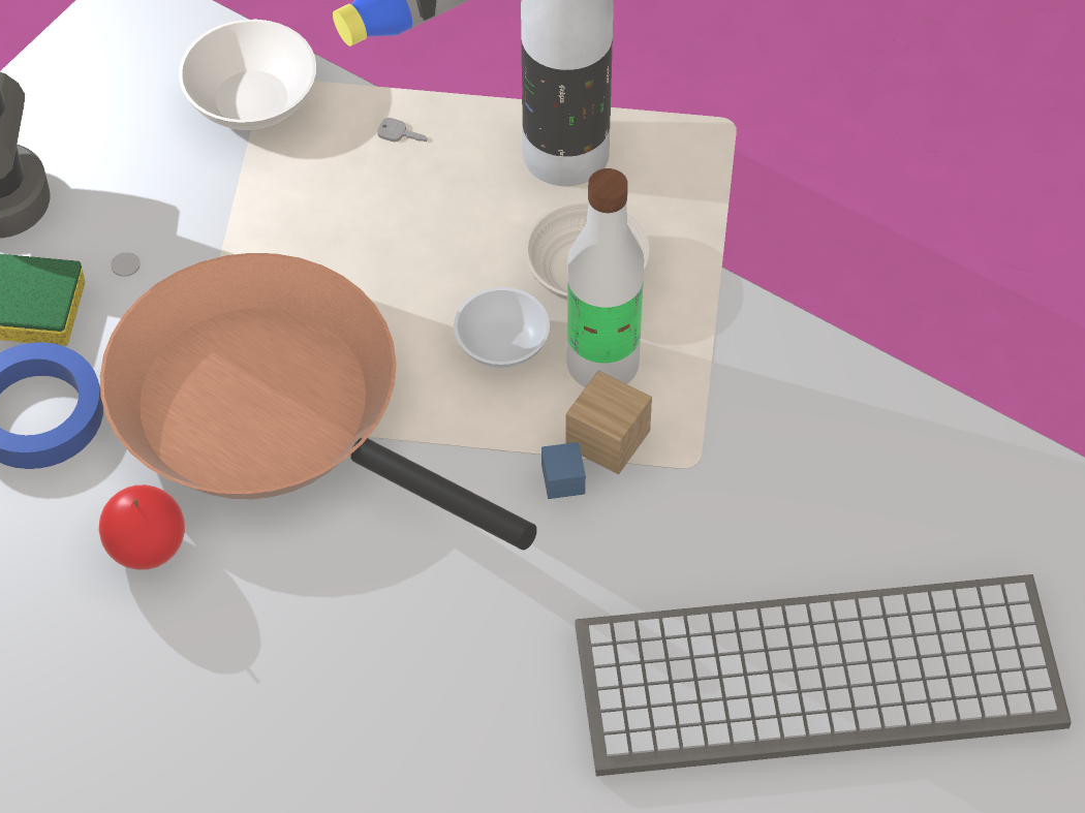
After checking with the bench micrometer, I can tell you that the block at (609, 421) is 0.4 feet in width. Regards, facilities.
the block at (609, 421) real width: 0.4 feet
